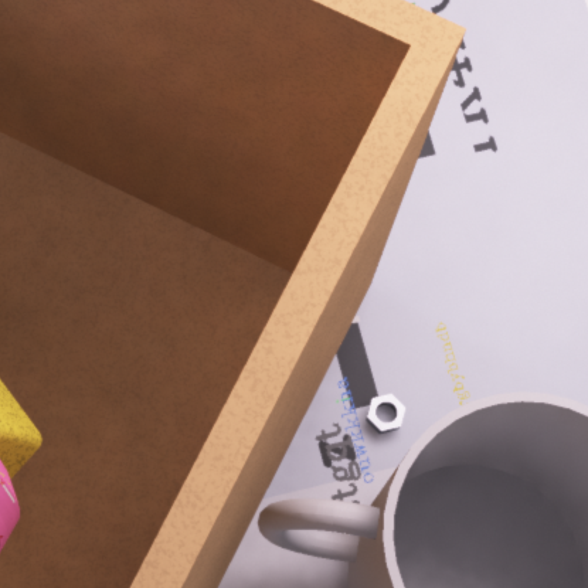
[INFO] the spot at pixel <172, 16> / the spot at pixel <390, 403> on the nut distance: 0.201 metres
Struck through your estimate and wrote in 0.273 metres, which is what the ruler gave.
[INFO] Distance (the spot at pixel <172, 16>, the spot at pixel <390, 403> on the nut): 0.273 metres
